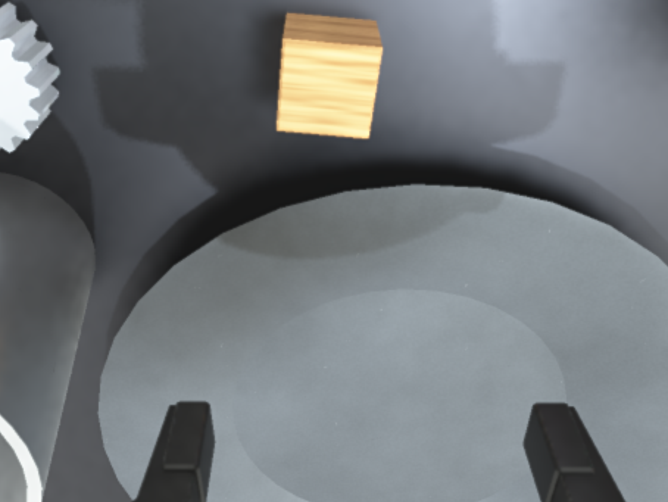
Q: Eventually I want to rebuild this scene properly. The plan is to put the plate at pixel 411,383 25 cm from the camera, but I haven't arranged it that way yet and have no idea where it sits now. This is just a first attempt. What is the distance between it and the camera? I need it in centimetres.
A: Maybe 23.4 cm.
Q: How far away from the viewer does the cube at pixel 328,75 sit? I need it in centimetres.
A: Depth: 15.1 cm.
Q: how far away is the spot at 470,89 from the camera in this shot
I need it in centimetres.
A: The spot at 470,89 sits about 17.7 cm away.
